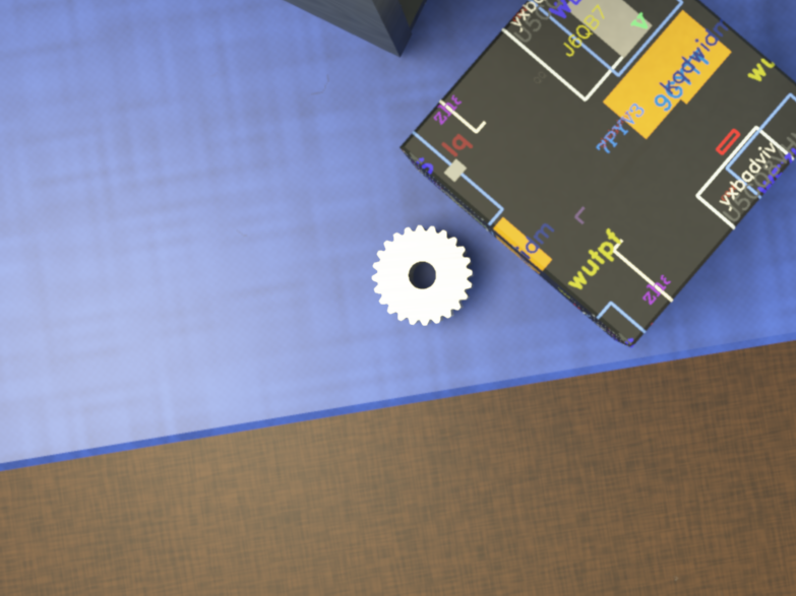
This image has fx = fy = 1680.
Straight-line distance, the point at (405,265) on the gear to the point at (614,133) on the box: 69mm.
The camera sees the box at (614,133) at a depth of 345mm.
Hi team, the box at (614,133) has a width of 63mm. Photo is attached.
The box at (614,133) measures 63mm across.
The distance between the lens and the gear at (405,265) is 388mm.
